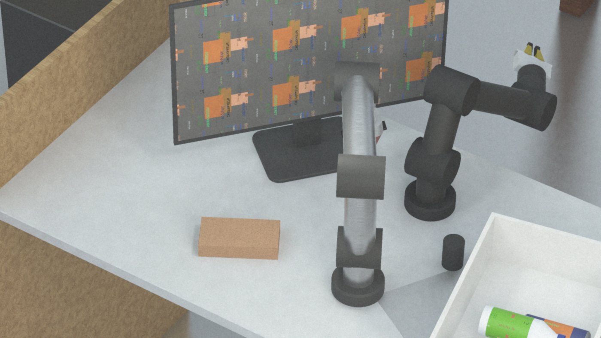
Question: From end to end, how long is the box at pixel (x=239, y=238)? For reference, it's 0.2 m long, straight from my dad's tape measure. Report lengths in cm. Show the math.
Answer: True size = 20.0 cm (from the question)
There's nothing to calculate: the length is 20.0 cm.
